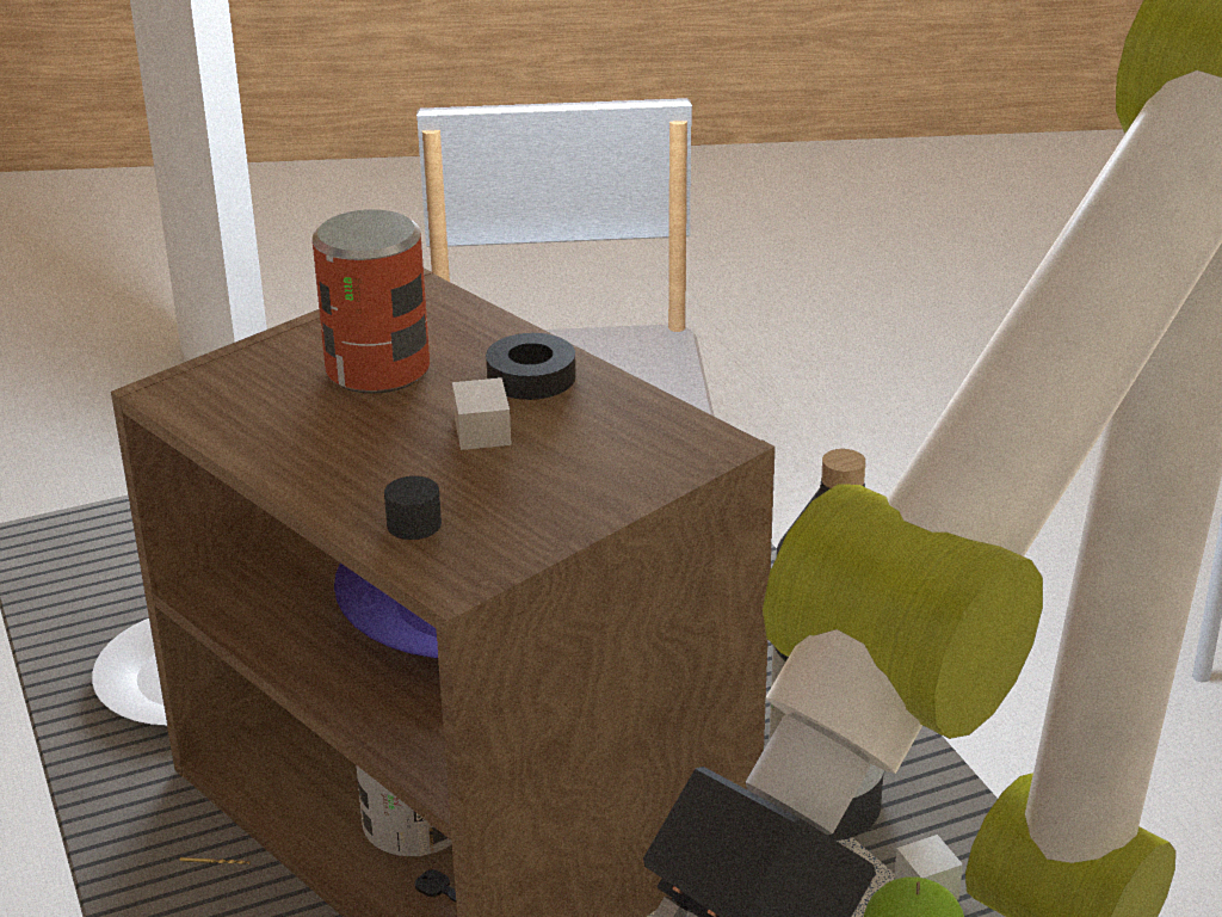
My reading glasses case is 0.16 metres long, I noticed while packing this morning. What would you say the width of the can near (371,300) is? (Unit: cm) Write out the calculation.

Depth: about 133.9 cm
Opposite edges: (319, 306), (423, 296)
Size in the image = sqrt((423 - 319)^2 + (306 - 296)^2) = 104 px
Focal length: about 1950 px
True size = depth * size in the image / focal length = 133.9 * 104 / 1950 = 7.1 cm
